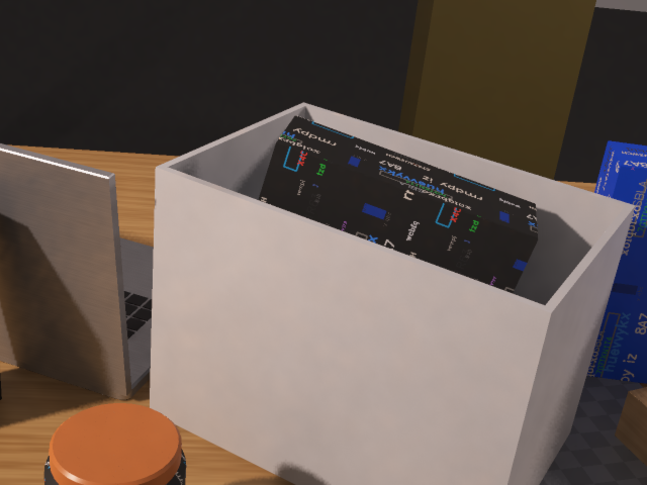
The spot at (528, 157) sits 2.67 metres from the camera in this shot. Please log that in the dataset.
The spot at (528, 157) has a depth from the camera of 2.67 metres.
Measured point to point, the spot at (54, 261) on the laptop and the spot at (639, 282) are 0.583 metres apart.
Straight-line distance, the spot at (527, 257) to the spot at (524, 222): 0.031 metres.
